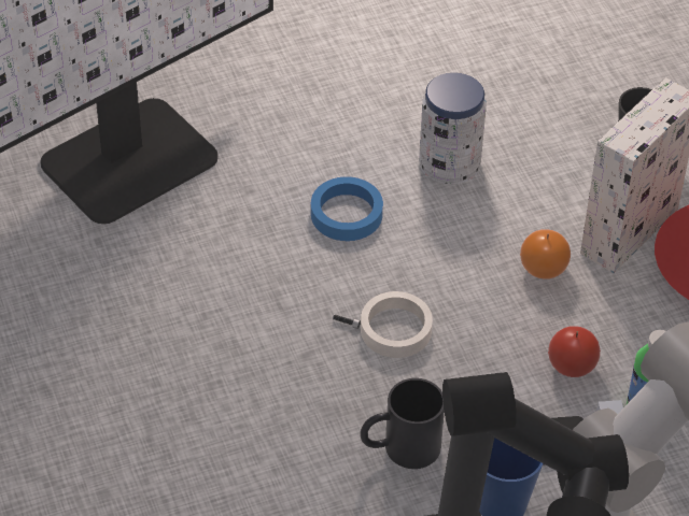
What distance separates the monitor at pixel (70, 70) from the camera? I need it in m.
2.68
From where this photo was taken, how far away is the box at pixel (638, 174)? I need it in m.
2.64
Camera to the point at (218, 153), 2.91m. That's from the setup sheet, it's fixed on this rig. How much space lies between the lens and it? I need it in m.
2.91
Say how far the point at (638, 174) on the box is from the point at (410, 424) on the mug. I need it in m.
0.47
